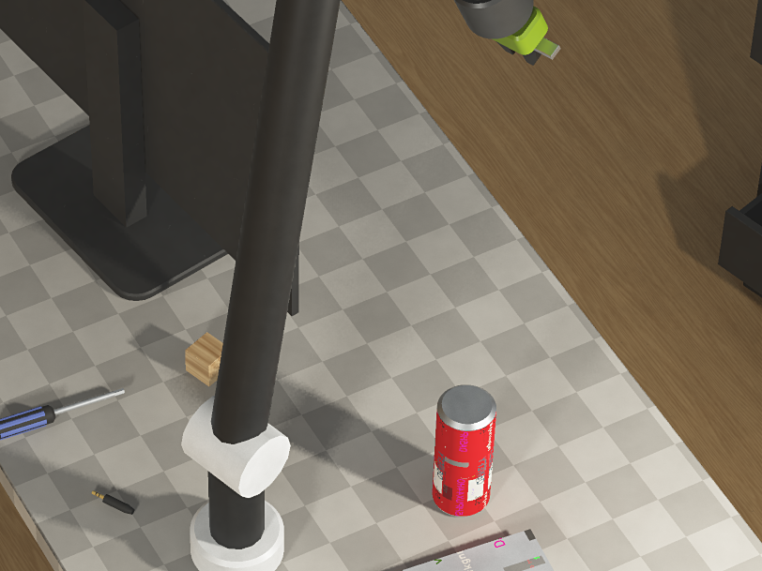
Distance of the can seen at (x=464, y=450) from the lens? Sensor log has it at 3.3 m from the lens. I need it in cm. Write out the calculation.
Distance from the camera = 330.0 cm (given)
There's nothing to calculate: the depth is 330.0 cm.
